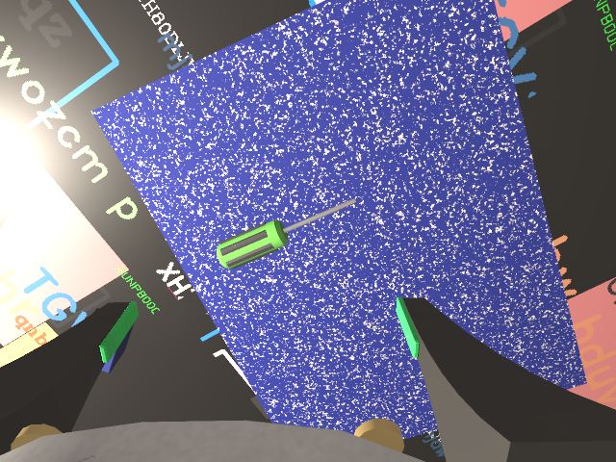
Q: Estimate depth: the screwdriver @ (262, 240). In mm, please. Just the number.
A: 302
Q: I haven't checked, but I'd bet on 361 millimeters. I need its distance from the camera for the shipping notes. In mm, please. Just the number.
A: 302
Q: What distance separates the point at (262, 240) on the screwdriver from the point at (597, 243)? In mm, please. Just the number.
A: 250
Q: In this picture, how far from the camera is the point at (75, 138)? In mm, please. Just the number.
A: 300
